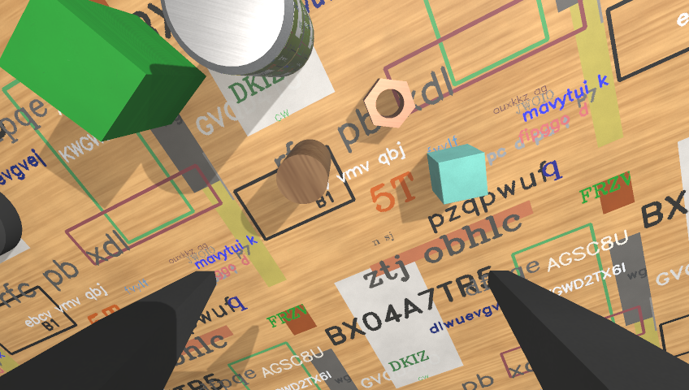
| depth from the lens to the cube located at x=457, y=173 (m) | 0.267 |
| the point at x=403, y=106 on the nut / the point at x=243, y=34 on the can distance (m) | 0.15 |
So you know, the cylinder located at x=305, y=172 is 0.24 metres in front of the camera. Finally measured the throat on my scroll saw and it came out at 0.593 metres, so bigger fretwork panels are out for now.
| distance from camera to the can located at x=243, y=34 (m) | 0.156 |
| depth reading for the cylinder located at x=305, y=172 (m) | 0.24 |
